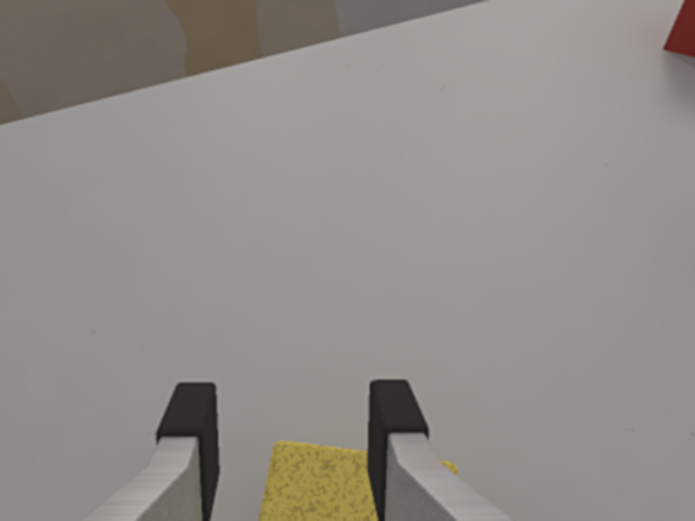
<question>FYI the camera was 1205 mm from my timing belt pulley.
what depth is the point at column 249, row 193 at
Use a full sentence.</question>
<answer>The camera is separated from the point at column 249, row 193 by 351 mm.</answer>
